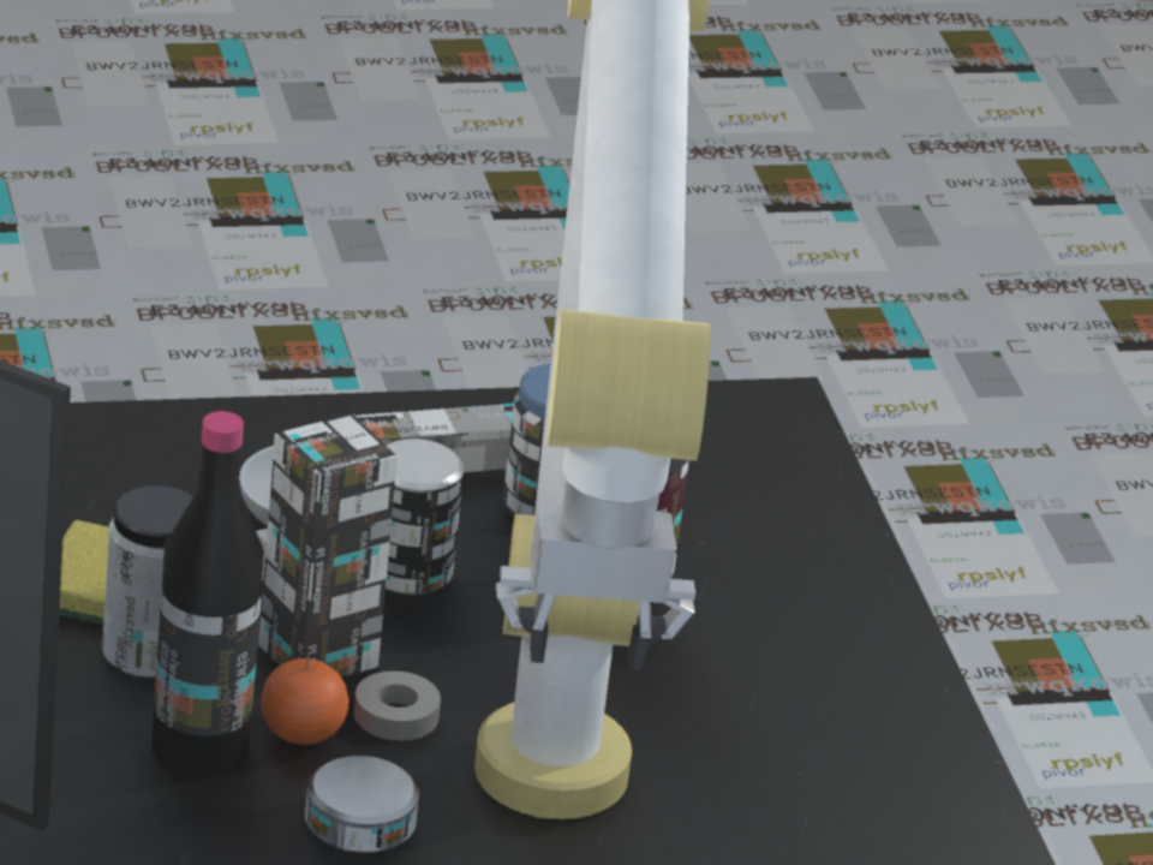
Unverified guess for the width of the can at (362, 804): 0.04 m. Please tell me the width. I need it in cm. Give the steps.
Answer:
Distance from the camera ≈ 366.4 cm
Opposite edges: (306, 799), (416, 810)
Apparent size = √((416 - 306)² + (810 - 799)²) = 111 px
Focal length ≈ 4830 px
Actual size = distance from the camera · apparent size / focal length = 366.4 · 111 / 4830 = 8.4 cm
